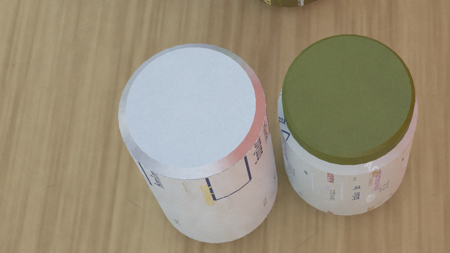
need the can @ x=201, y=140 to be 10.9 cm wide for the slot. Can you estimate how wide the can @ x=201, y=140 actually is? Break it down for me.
Depth ≈ 42.6 cm
Edge pixels: (144, 176), (266, 107)
Span in pixels = sqrt((266 - 144)^2 + (176 - 107)^2) = 140 px
Focal length ≈ 950 px
Real span = depth * span in pixels / focal length = 42.6 * 140 / 950 = 6.3 cm
